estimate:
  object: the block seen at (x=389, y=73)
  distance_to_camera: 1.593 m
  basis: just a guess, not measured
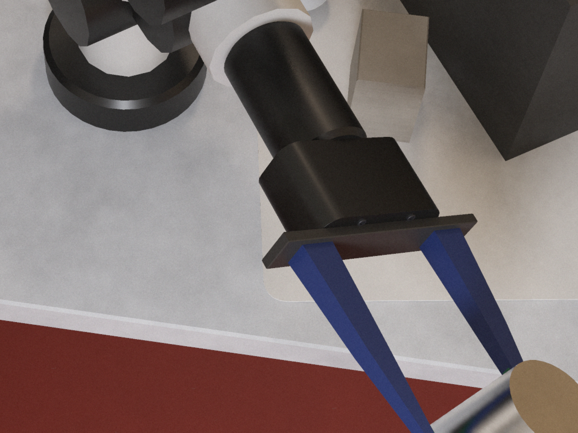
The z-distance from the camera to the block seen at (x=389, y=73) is 0.9 m.
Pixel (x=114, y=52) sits 0.899 m from the camera.
